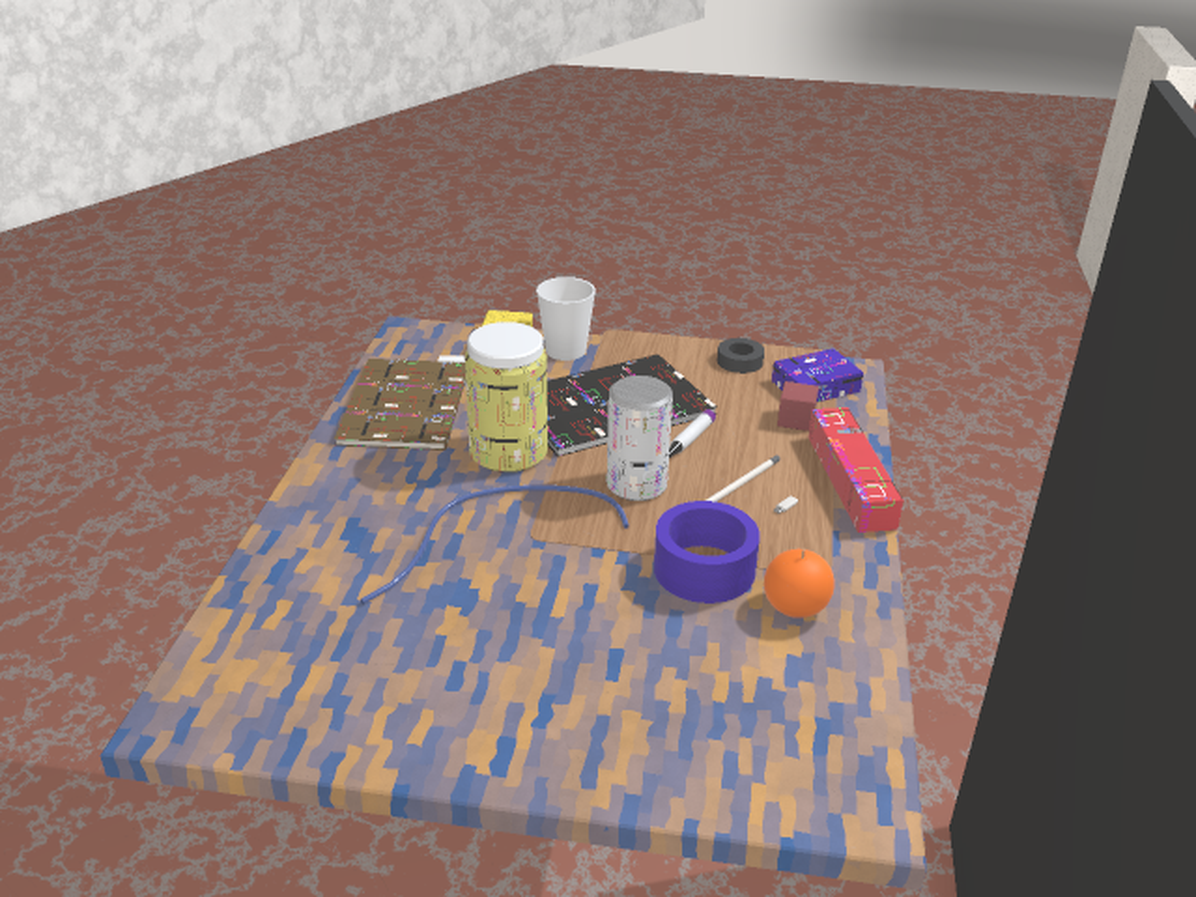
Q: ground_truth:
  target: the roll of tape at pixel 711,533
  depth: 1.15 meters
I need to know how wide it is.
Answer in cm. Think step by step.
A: Depth = 115.0 cm (your figure)
Opposite edges: (654, 547), (757, 556)
Size in the image = sqrt((757 - 654)^2 + (556 - 547)^2) = 103 px
Focal length ≈ 1200 px
Actual size = depth * size in the image / focal length = 115.0 * 103 / 1200 = 9.9 cm
